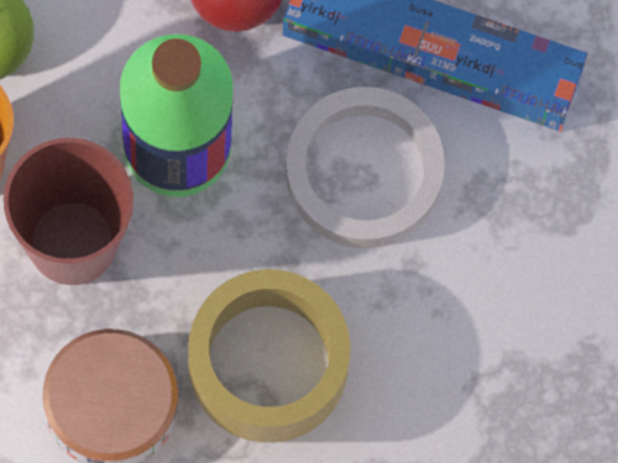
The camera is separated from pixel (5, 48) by 319 centimetres.
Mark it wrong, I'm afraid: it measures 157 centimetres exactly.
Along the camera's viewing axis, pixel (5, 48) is 157 centimetres out.
